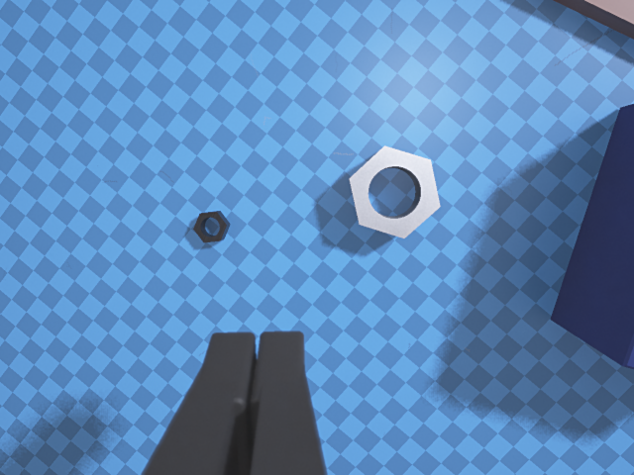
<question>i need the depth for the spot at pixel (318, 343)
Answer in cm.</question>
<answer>~22.1 cm.</answer>
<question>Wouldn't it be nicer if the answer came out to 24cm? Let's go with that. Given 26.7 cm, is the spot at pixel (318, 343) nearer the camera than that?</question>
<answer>Yes.</answer>
